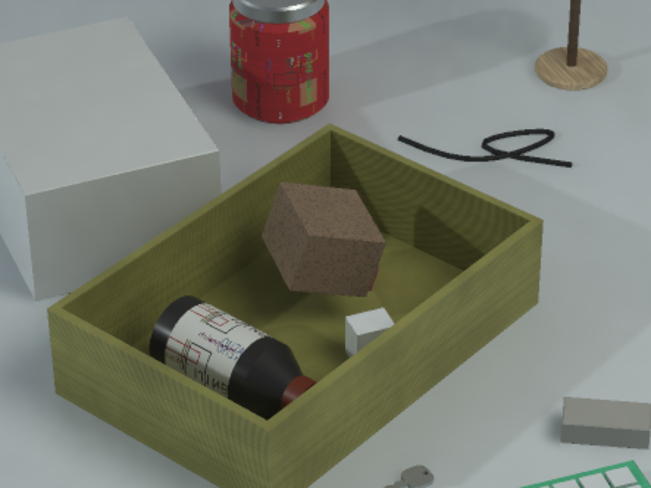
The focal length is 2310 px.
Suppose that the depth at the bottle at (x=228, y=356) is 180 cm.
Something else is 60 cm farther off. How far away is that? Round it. 240 cm.
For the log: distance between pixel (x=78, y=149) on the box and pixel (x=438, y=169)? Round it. 35 cm.
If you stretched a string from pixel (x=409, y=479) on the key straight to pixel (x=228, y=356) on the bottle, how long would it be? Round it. 17 cm.
